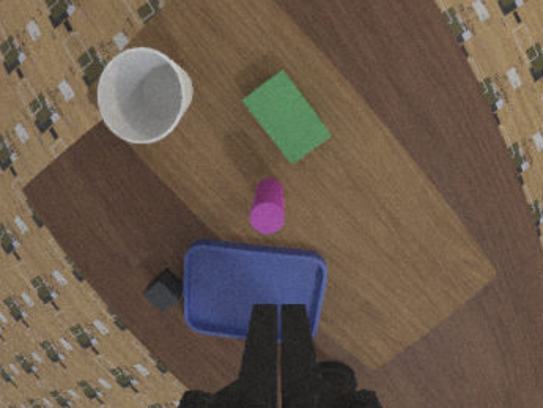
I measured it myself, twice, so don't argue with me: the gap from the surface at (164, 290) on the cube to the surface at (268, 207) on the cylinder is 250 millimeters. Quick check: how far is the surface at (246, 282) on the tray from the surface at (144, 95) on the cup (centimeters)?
34
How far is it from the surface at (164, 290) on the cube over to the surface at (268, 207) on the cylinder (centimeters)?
25
